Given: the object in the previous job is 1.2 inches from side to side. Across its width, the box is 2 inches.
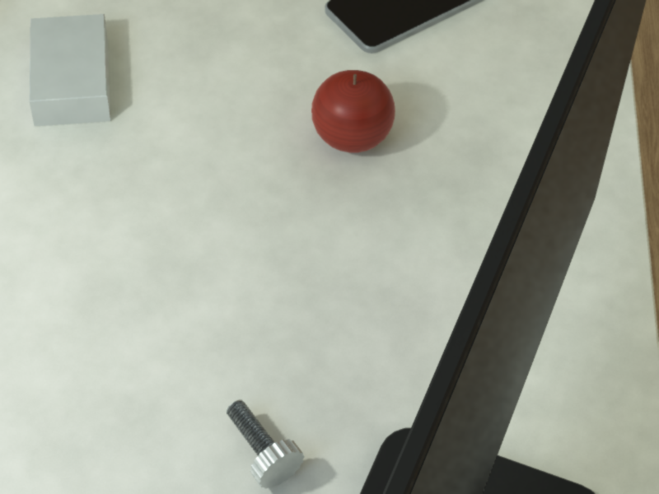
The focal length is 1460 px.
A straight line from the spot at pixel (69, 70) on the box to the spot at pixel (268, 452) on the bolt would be 12 inches long.
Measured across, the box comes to 2 inches.
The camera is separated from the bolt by 30 inches.
